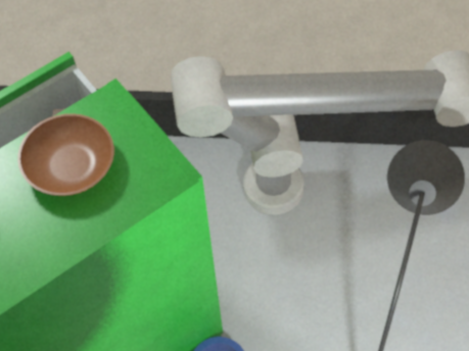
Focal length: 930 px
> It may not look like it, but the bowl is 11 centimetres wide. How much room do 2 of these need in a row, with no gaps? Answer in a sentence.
Going by the figure you gave, it's 22 centimetres.
